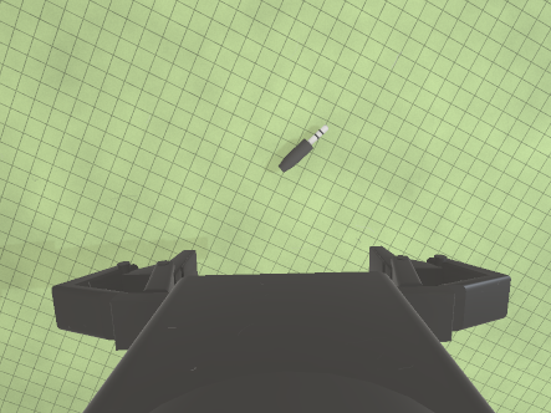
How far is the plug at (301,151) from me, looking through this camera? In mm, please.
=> It's about 195 millimeters away.
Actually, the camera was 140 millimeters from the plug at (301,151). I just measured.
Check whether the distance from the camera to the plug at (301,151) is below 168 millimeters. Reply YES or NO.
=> YES
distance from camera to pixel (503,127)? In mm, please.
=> The depth is 144 millimeters.
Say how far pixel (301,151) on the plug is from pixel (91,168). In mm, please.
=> I get 88 millimeters.
